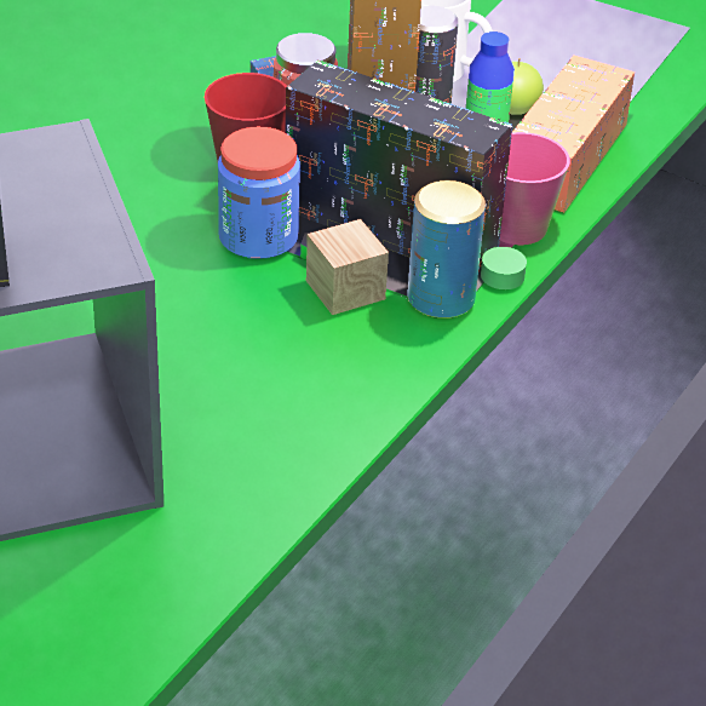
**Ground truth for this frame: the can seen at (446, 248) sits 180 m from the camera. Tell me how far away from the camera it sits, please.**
Roughly 1.63 m. The 180 m figure must have the wrong number or unit.

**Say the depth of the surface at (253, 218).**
Somewhere near 1.71 m.

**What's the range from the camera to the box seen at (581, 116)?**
The box seen at (581, 116) sits about 1.84 m away.

